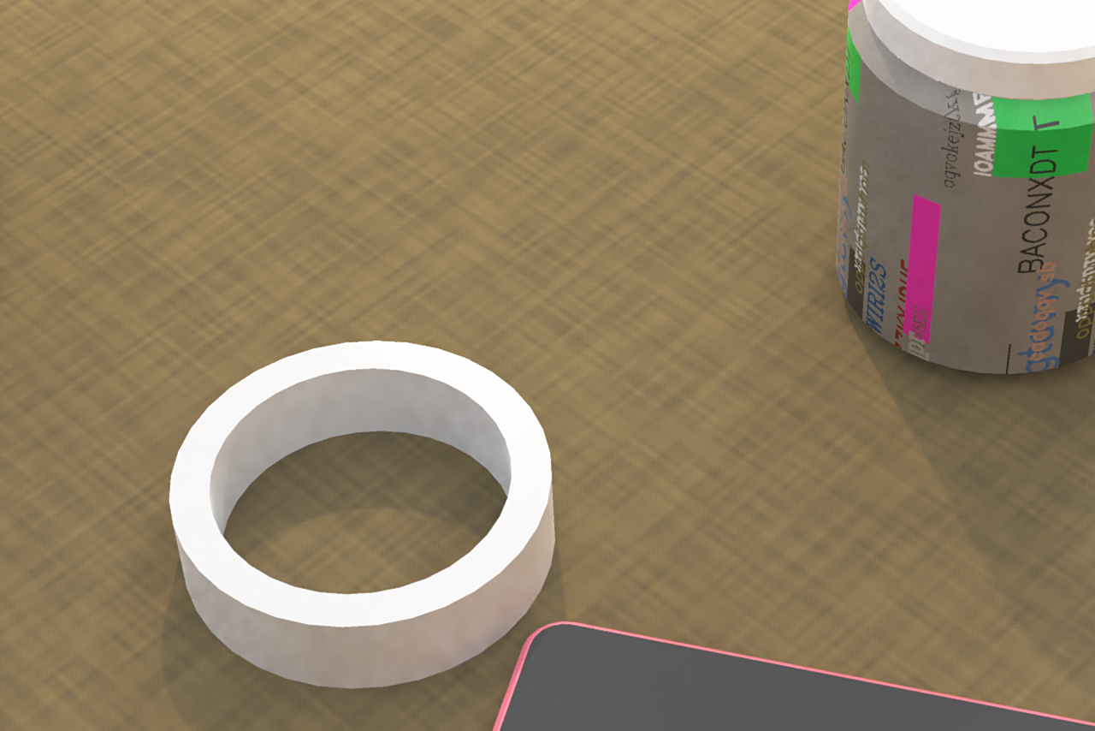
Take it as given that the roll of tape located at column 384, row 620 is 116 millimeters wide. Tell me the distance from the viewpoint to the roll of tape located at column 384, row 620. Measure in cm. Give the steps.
Actual size ≈ 11.6 cm, as given
Edges: (173, 526), (552, 503)
Apparent size = √((552 - 173)² + (526 - 503)²) = 380 px
Focal length ≈ 2680 px
Distance = focal length × actual size / apparent size = 2680 × 11.6 / 380 = 81.8 cm
